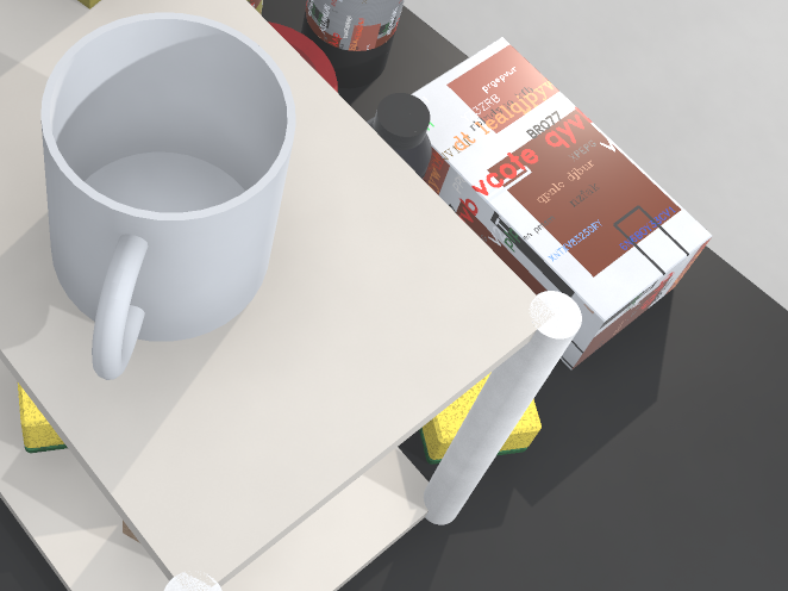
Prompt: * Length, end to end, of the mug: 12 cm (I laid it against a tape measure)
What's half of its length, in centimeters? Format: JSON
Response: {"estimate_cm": 6}

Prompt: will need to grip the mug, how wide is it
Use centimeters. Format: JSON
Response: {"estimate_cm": 8}

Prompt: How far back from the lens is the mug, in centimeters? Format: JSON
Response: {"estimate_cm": 53.7}

